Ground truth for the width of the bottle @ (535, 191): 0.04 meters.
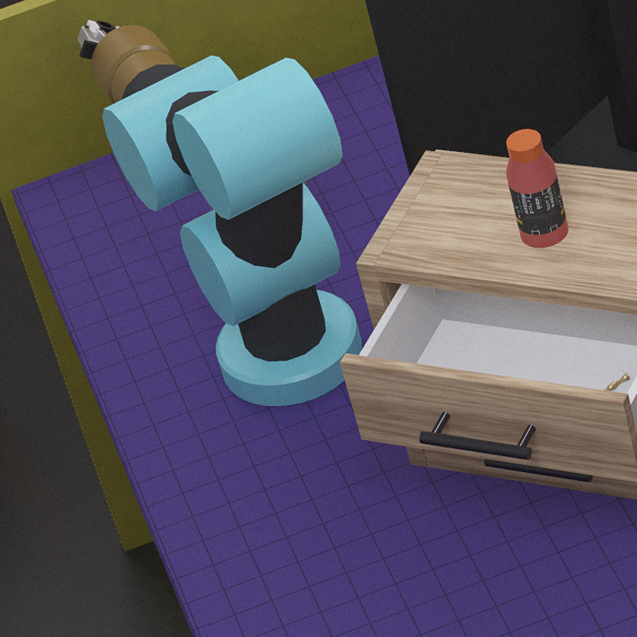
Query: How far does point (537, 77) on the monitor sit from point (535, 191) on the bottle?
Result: 0.37 meters
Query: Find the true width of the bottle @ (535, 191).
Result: 0.04 meters
